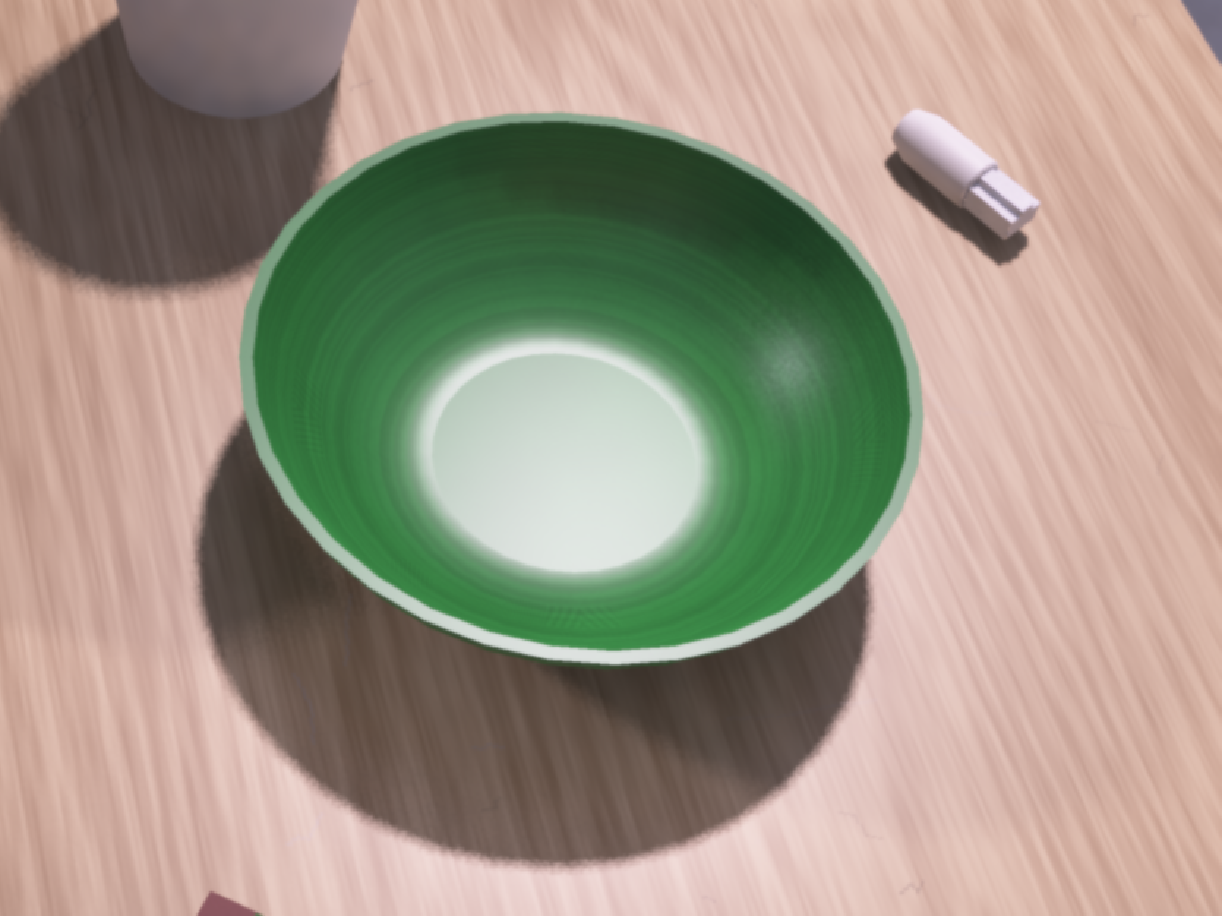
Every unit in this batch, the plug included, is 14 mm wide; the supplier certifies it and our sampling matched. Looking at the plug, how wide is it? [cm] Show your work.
Real size ~ 1.4 cm (your figure)
Answer: 1.4 cm
